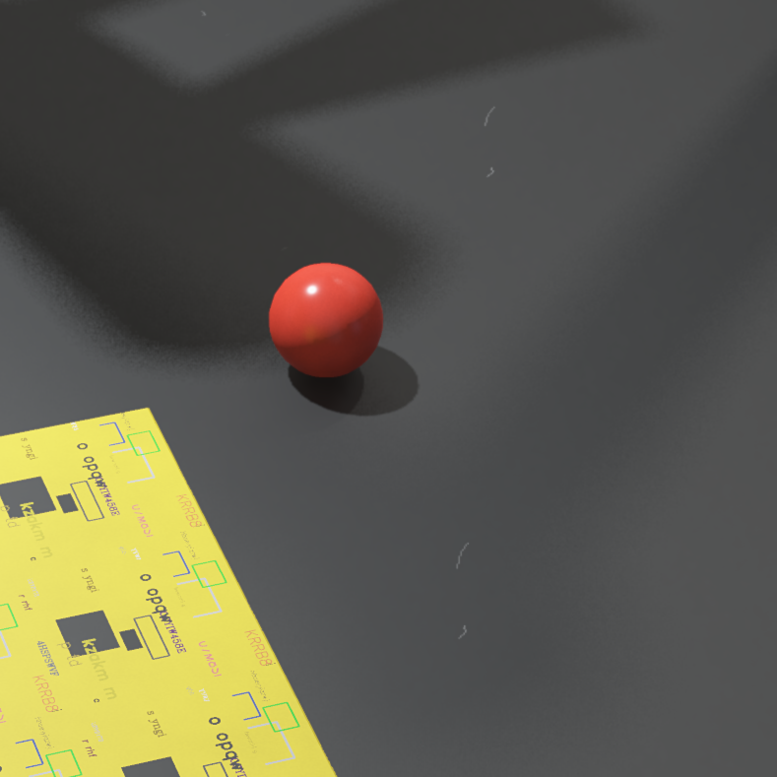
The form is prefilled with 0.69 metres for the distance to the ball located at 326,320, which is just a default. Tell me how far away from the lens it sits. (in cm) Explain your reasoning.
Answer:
True size ≈ 4.2 cm
Opposite edges: (269, 320), (382, 320)
Apparent size = 382 − 269 = 113 px
Focal length ≈ 3660 px
Depth = focal length × true size / apparent size = 3660 × 4.2 / 113 = 136.0 cm
